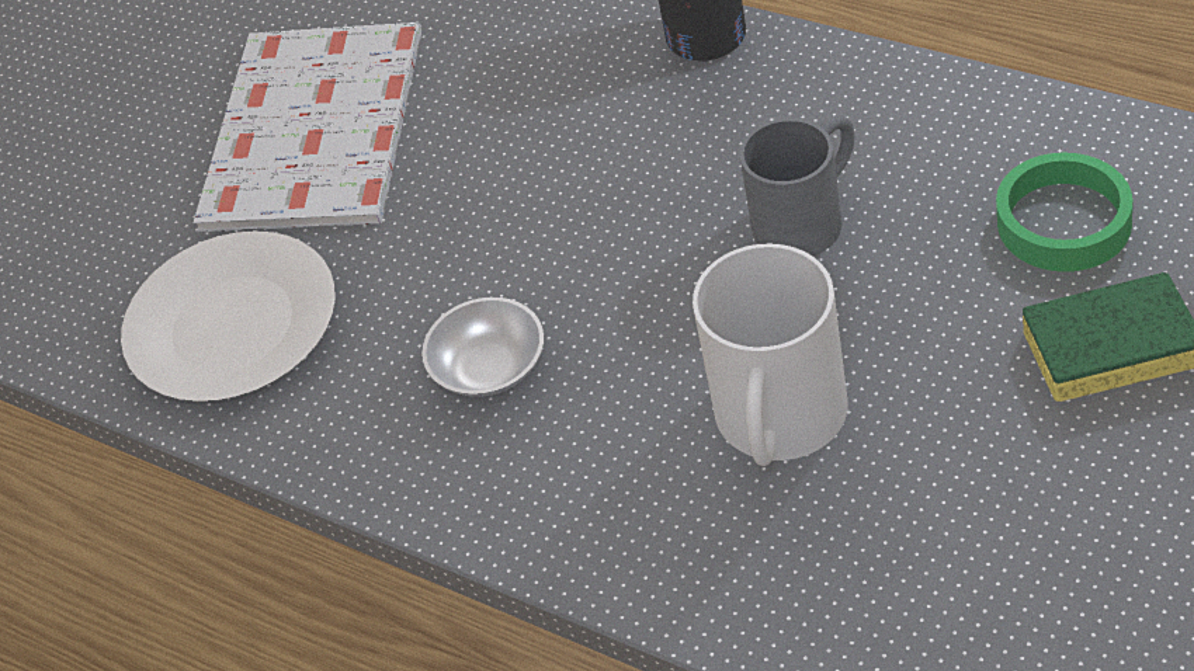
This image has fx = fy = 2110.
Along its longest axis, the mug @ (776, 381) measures 0.14 meters.
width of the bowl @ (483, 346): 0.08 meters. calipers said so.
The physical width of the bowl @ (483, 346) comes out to 0.08 meters.
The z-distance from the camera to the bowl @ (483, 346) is 1.44 meters.
